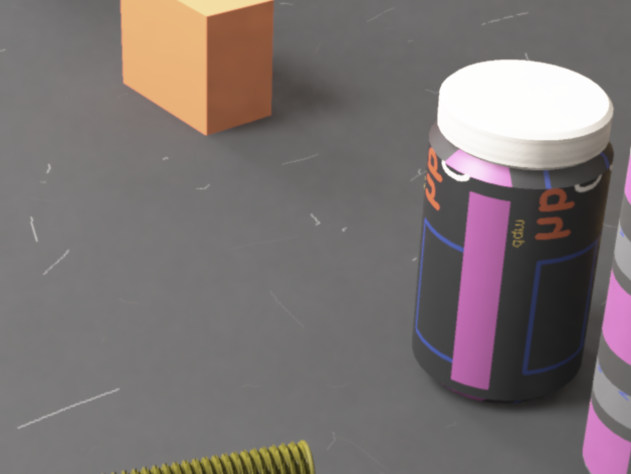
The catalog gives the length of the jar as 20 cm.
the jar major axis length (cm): 20
